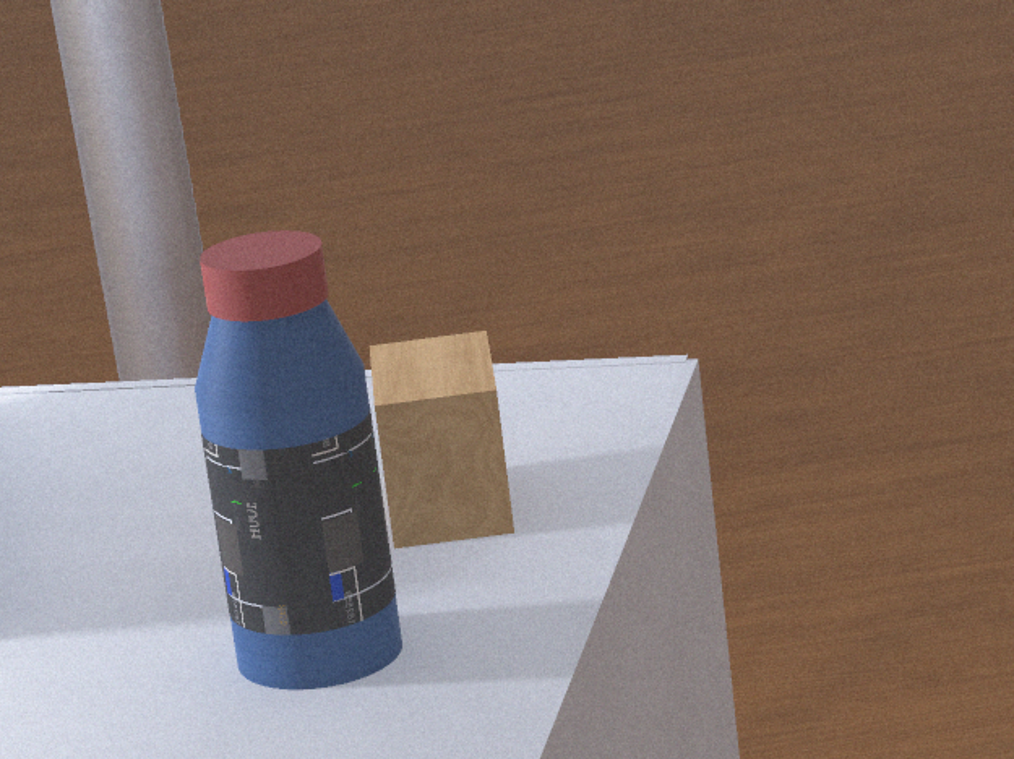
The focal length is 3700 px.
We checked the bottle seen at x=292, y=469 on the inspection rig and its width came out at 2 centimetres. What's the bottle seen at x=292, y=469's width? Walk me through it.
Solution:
Real size = 2.0 cm (from the question)
So the width is 2.0 cm.
